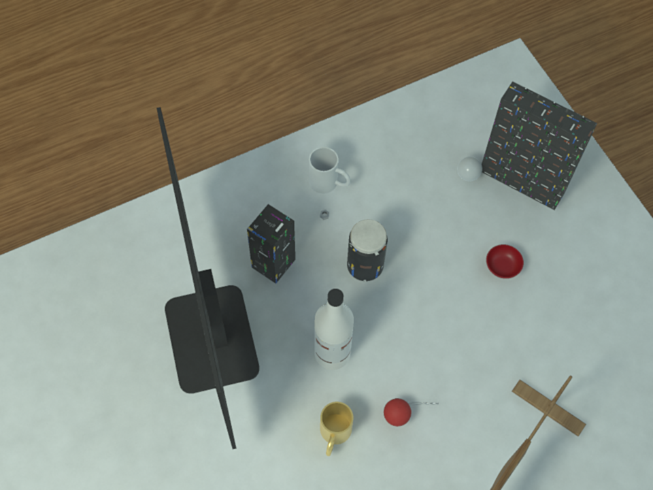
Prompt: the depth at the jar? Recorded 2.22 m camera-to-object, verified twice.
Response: 2.22 m

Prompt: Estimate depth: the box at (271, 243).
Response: 2.18 m

